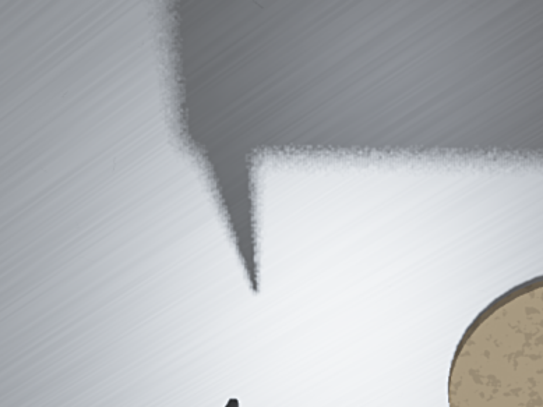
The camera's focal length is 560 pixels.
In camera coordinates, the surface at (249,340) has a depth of 20.8 centimeters.
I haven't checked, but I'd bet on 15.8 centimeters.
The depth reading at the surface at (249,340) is 20.8 centimeters.
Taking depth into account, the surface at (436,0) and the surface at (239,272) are 11 centimeters apart.
